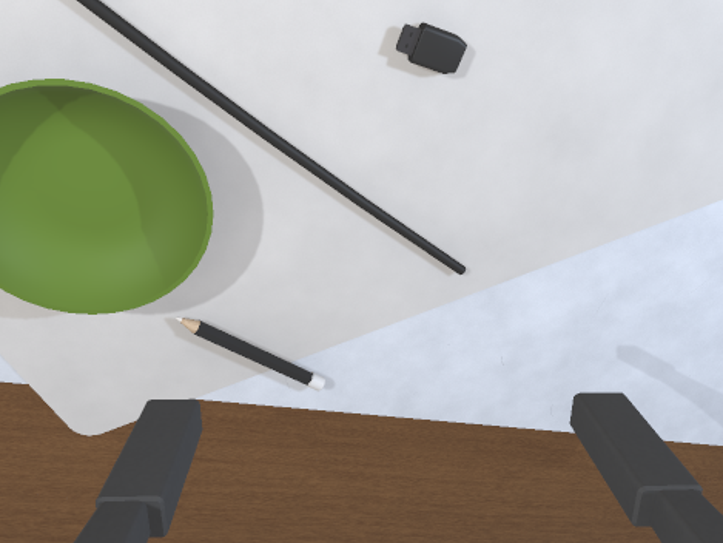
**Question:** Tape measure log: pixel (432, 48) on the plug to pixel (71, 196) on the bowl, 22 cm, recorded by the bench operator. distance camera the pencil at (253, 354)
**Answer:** 43.3 cm

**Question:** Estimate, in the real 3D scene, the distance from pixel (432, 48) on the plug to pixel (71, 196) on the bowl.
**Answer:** 22 cm

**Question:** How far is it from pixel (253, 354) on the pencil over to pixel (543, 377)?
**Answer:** 24.4 cm

